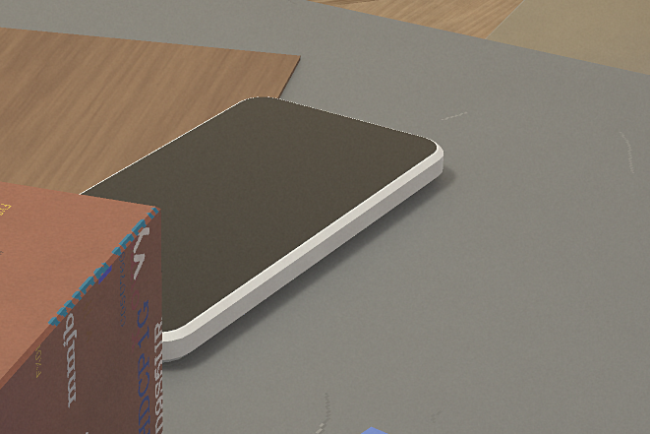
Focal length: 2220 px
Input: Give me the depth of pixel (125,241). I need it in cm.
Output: 42.9
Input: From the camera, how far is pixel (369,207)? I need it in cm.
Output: 59.6
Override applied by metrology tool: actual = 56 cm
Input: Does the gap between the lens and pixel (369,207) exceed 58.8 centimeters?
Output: No
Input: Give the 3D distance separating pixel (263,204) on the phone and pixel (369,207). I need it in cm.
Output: 2.7
